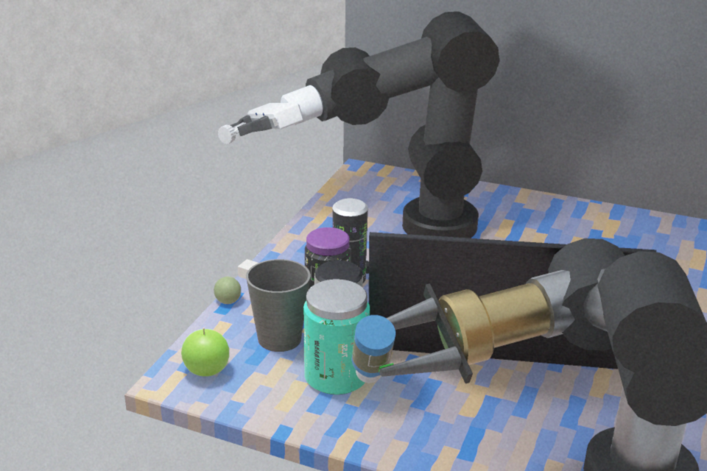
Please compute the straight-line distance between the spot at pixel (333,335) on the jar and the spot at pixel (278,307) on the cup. Approx. 118 millimetres.
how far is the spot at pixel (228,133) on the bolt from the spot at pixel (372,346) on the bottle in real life Approx. 582 millimetres.
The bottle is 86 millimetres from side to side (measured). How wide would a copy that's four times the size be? 344 millimetres.
